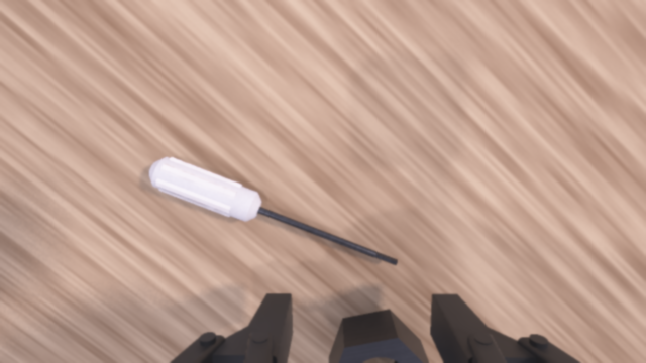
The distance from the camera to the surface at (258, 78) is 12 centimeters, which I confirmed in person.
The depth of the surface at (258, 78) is 12 centimeters.
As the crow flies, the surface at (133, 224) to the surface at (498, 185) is 14.2 centimeters.
